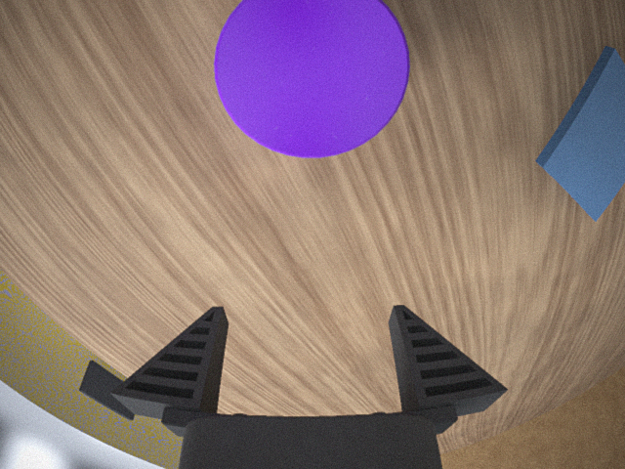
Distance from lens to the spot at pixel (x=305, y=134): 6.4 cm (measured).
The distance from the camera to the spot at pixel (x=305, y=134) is 6.4 cm.
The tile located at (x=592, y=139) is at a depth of 9.4 cm.
